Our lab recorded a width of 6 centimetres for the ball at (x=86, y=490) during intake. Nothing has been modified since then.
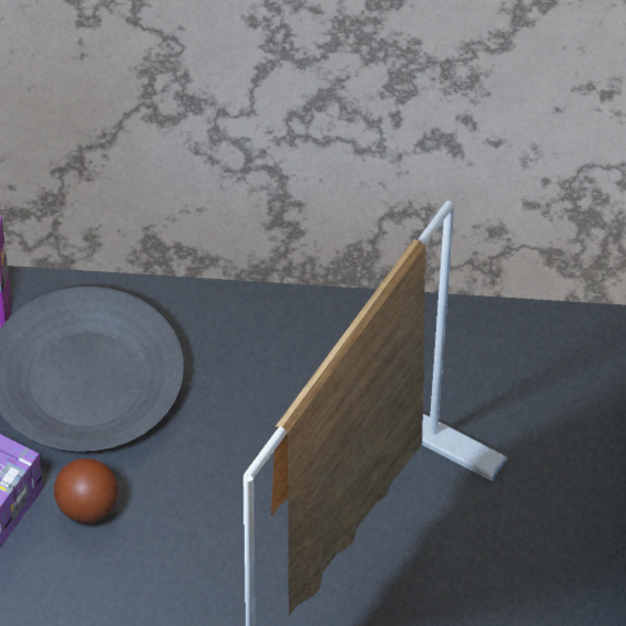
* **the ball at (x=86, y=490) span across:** 6 centimetres.
